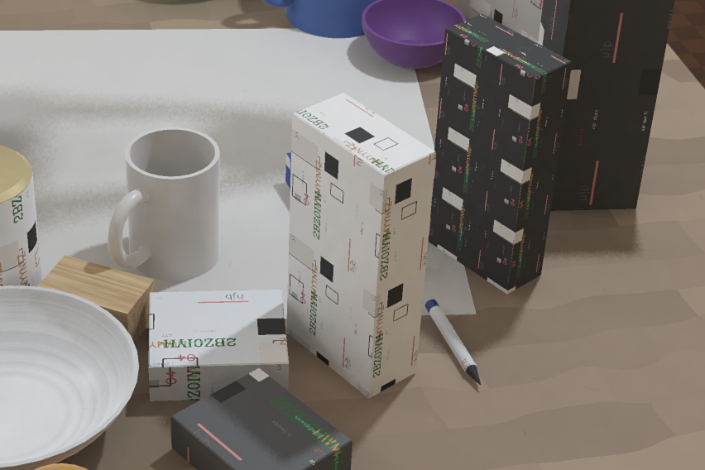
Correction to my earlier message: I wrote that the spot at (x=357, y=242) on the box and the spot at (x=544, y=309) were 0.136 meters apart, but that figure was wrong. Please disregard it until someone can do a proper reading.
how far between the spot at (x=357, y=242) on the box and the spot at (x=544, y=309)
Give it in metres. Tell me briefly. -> They're about 0.202 meters apart.
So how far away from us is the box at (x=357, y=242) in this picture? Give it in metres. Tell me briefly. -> Around 0.991 meters.
